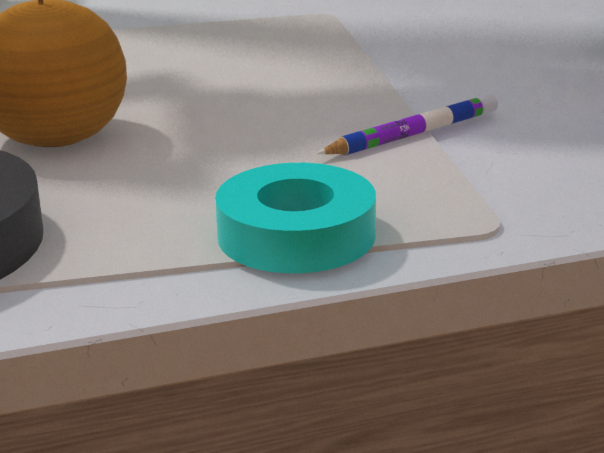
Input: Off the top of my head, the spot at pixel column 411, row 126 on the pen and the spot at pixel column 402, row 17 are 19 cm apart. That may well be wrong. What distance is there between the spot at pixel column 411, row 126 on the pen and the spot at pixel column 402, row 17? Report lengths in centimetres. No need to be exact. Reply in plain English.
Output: Around 22 cm, point to point.
